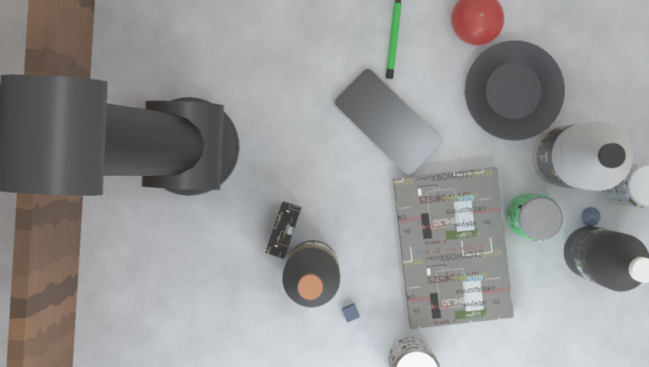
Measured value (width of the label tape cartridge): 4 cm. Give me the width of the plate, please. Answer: 14 cm
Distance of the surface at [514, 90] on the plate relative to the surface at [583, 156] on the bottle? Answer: 28 cm
